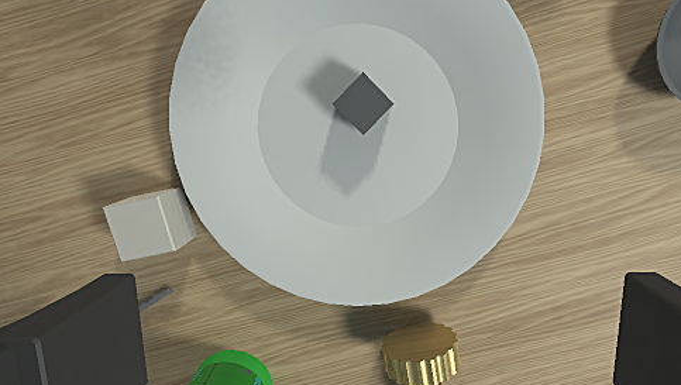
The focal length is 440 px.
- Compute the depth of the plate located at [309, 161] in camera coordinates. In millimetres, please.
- Seen from the camera, the plate located at [309, 161] lies at a depth of 277 mm.
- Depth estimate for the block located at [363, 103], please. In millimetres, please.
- The camera sees the block located at [363, 103] at a depth of 244 mm.
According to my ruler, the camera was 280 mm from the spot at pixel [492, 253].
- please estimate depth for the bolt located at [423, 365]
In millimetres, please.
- The range from the camera to the bolt located at [423, 365] is 248 mm.
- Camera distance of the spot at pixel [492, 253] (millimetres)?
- Along the camera's viewing axis, the spot at pixel [492, 253] is 280 mm out.
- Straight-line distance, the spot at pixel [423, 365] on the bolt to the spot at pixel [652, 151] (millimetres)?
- A straight line from the spot at pixel [423, 365] on the bolt to the spot at pixel [652, 151] would be 193 mm long.
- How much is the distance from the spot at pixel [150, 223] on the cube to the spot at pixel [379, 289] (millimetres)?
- Measured in 3D, the distance from the spot at pixel [150, 223] on the cube to the spot at pixel [379, 289] is 140 mm.
